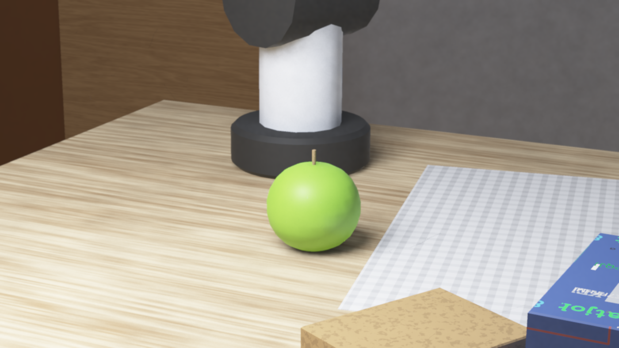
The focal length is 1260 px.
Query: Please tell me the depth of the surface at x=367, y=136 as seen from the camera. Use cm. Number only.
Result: 103.2
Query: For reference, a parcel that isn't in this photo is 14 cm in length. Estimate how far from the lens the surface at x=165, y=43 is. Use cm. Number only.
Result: 209.9
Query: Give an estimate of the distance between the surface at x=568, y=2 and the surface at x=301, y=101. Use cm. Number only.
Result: 225.4
